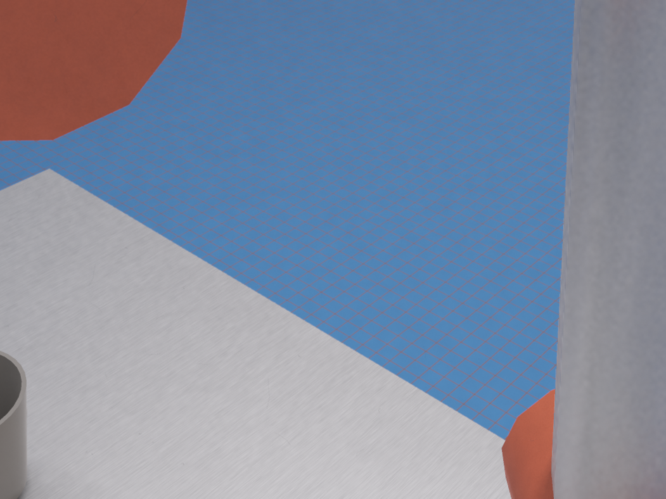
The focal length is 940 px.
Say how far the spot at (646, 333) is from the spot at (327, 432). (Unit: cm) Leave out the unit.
39
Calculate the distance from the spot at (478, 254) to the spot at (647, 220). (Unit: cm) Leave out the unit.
216.3
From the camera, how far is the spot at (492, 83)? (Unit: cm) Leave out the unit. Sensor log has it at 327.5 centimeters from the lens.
327.5
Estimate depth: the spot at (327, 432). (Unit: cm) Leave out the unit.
68.9
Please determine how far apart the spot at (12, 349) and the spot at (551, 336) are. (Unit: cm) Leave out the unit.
162.8
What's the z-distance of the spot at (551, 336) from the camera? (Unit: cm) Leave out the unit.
219
